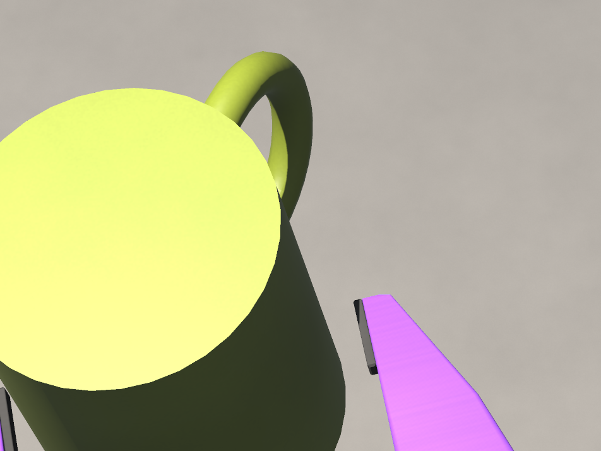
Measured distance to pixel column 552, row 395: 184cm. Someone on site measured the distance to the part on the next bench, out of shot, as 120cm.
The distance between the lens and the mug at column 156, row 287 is 61cm.
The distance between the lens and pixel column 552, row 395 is 184cm.
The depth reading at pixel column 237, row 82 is 65cm.
